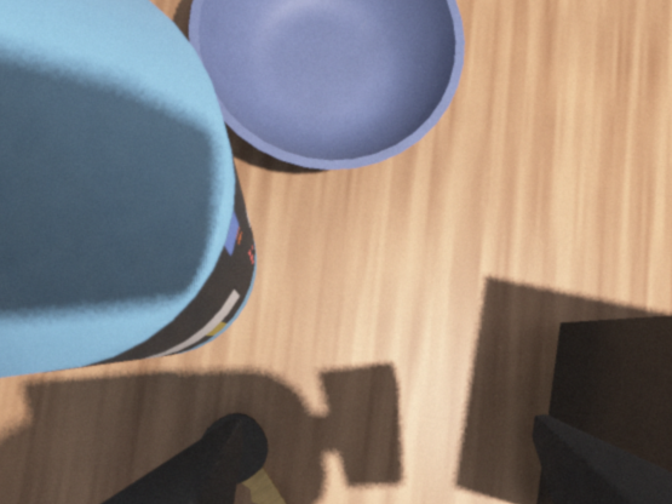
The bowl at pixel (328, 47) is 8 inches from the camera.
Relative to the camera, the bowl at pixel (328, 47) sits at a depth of 8 inches.
